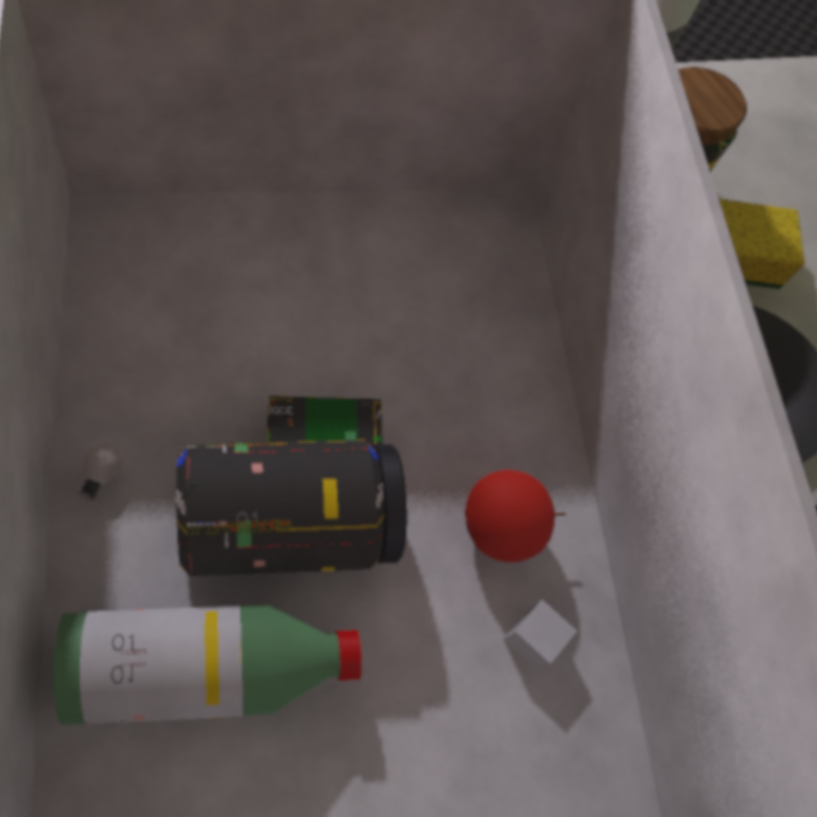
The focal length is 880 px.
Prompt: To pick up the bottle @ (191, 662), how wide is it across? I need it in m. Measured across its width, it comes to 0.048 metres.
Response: 0.048 metres

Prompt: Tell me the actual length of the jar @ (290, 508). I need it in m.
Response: 0.107 metres

